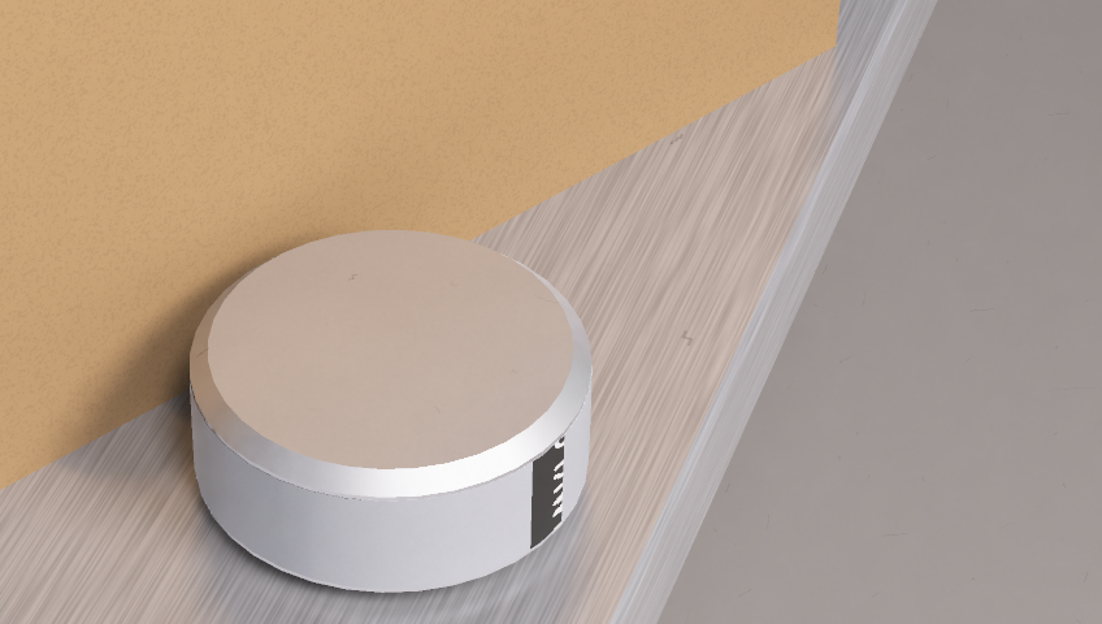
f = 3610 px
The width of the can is 8.3 centimetres.
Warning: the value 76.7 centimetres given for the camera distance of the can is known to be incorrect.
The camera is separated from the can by 74.3 centimetres.
